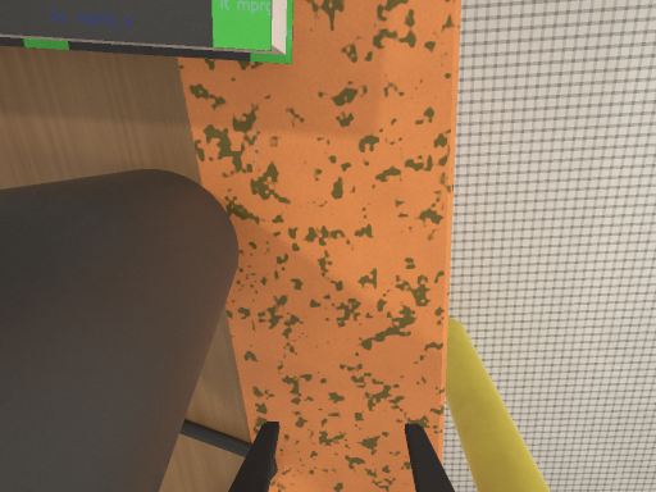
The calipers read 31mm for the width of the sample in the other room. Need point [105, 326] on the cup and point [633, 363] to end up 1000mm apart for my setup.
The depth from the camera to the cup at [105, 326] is 50mm.
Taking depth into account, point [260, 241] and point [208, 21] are 62mm apart.
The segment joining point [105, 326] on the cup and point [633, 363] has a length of 1179mm.
